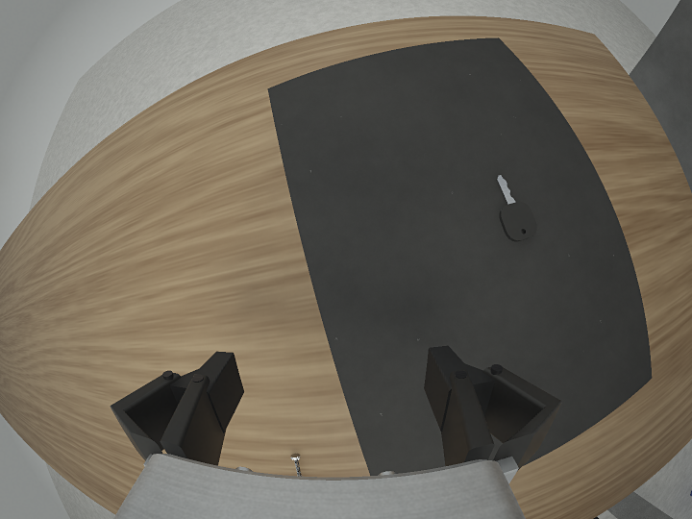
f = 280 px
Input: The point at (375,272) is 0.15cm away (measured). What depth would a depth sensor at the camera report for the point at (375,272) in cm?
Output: Roughly 18.3cm. The 0.15cm figure must have the wrong number or unit.
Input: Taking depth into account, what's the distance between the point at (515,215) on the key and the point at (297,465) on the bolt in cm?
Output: 23.9cm or so.
